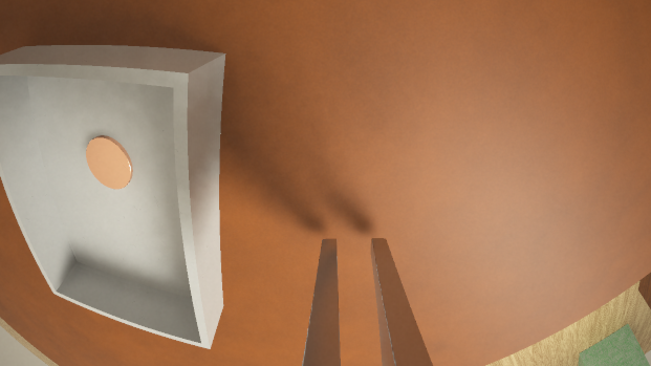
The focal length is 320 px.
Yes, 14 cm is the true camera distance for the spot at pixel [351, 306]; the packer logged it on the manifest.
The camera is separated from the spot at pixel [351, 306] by 14 cm.
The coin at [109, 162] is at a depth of 9.9 cm.
